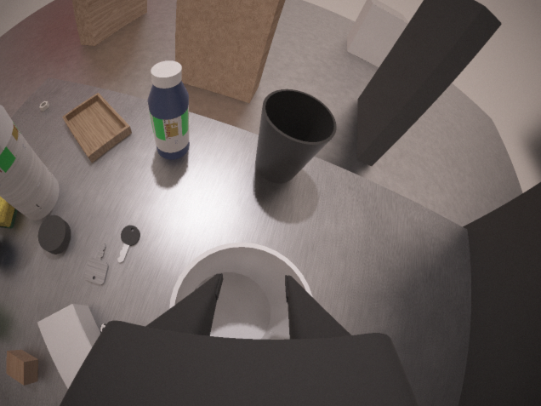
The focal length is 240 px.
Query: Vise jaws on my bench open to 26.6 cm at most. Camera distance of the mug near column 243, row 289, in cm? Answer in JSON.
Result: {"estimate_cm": 23.8}
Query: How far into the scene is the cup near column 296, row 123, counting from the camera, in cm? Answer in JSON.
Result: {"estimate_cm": 29.1}
